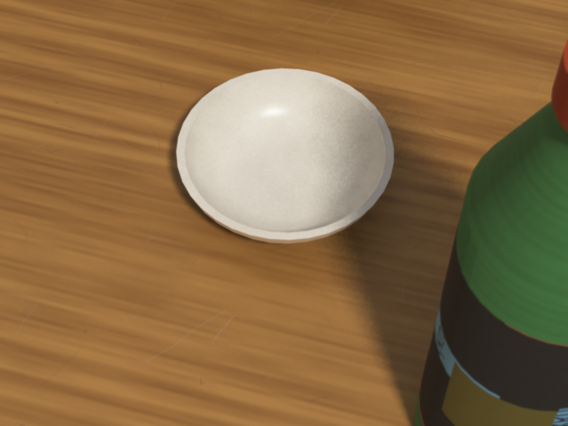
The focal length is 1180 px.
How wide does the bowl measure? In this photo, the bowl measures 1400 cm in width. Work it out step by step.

1400 cm can't be right, so I'll go by the picture.
Distance from the camera ≈ 42.9 cm
Edges: (176, 156), (393, 156)
Span in pixels = 393 - 176 = 217 px
True span = distance from the camera * span in pixels / focal length = 42.9 * 217 / 1180 = 7.9 cm
